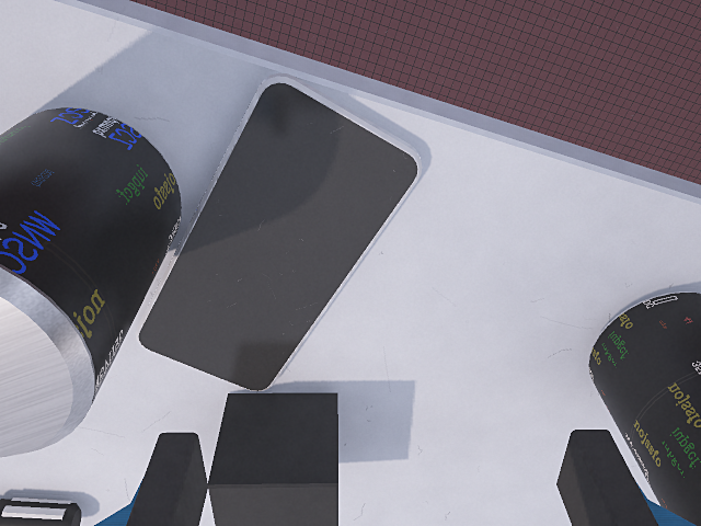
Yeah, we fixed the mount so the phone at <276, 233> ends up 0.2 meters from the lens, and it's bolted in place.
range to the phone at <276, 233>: 0.2 meters.
